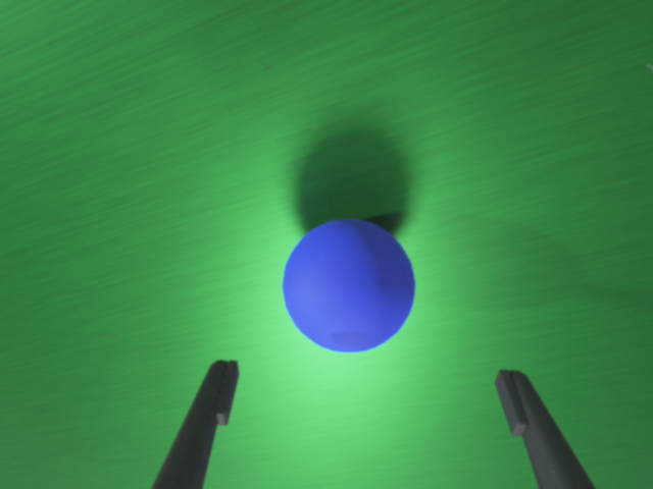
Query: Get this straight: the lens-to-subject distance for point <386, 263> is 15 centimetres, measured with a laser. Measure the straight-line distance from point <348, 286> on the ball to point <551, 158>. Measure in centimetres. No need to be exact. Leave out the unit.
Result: 9
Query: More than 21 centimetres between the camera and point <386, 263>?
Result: No.
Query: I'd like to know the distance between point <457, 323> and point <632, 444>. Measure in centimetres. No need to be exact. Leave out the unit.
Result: 17
